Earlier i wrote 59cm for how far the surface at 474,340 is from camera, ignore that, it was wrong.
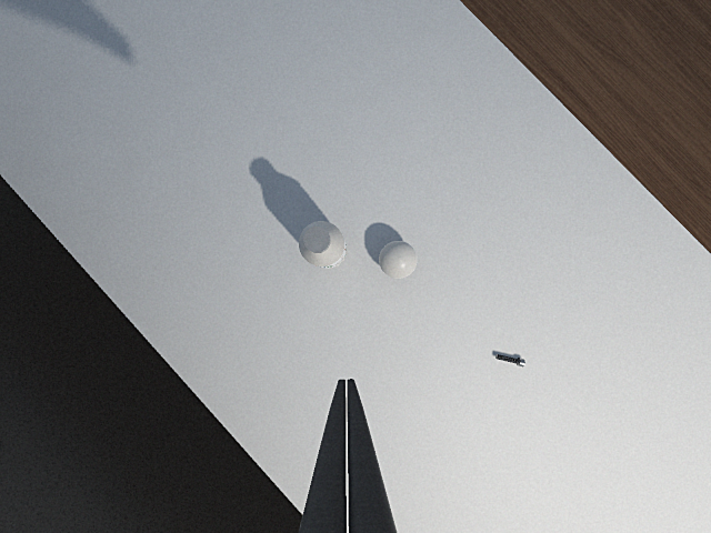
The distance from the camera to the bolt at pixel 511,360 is 47.9cm.
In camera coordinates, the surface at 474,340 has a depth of 49.1cm.
